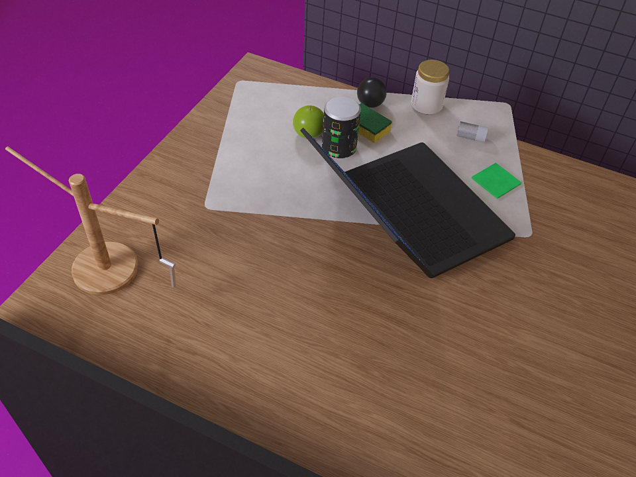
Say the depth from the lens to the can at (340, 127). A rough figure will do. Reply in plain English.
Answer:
The distance from the camera to the can at (340, 127) is 134 cm.
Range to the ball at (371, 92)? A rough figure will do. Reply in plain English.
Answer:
Measured from the camera, the ball at (371, 92) is 148 cm away.
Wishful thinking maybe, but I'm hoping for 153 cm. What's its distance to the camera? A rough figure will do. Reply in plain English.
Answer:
The camera sees the ball at (371, 92) at a depth of 148 cm.
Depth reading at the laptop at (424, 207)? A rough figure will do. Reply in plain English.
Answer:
Seen from the camera, the laptop at (424, 207) lies at a depth of 131 cm.
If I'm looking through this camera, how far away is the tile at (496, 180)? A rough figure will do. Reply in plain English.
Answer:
The camera is separated from the tile at (496, 180) by 138 cm.
